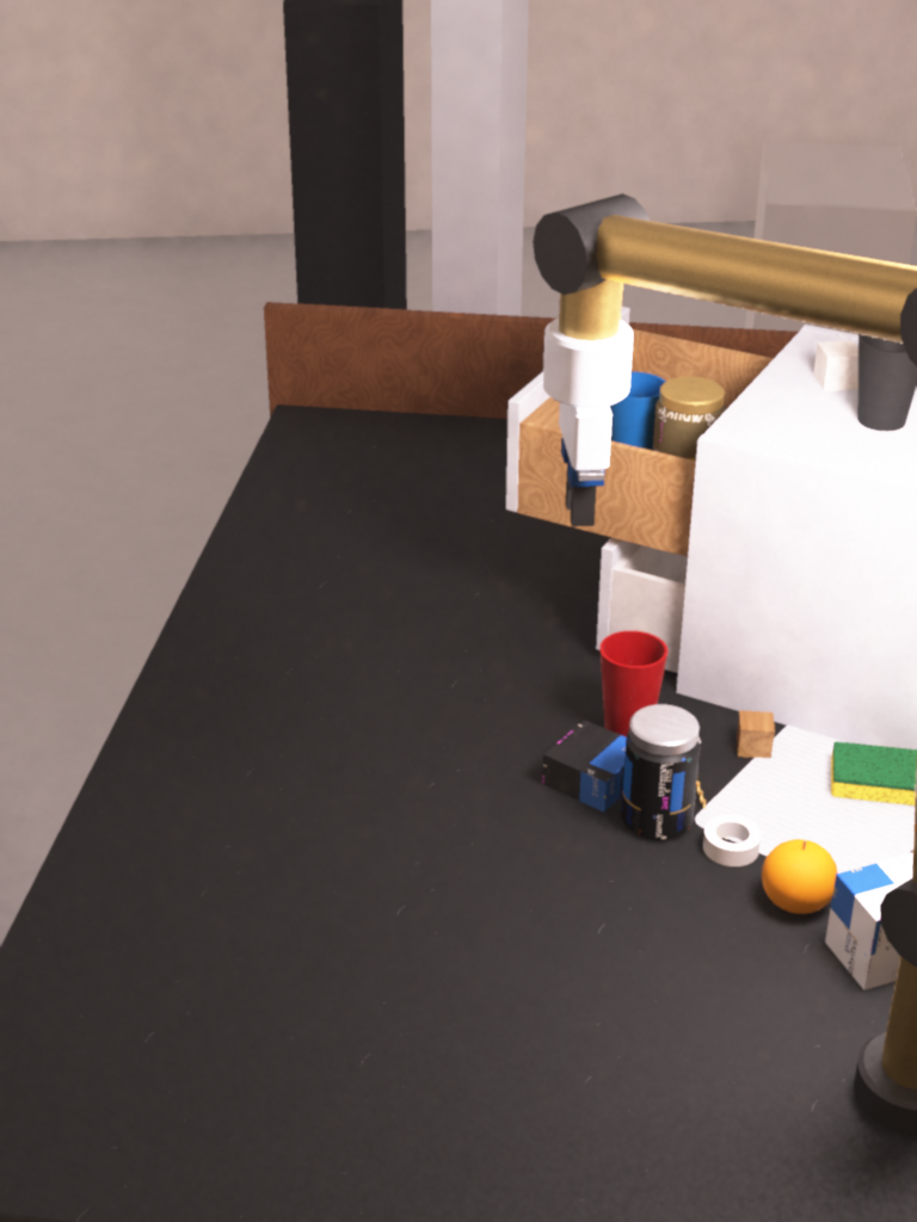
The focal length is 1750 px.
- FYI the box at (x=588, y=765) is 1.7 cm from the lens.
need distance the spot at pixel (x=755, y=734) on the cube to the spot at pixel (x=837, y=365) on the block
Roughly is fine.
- It comes to 0.4 meters.
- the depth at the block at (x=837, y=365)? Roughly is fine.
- Its depth is about 1.8 meters.
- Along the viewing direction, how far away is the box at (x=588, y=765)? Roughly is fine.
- It looks closer to 1.7 meters, so I'd double-check that 1.7 cm.
